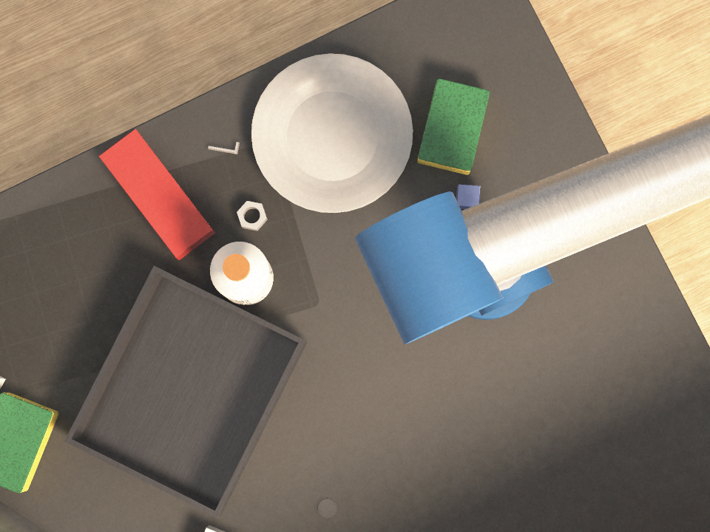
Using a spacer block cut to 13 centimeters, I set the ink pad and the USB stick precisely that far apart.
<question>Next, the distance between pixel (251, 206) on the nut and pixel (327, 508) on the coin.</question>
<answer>About 38 centimeters</answer>
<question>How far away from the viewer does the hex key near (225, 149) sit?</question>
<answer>About 173 centimeters</answer>
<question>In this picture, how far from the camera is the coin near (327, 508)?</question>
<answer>About 169 centimeters</answer>
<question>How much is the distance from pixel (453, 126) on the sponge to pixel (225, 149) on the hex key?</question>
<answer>About 28 centimeters</answer>
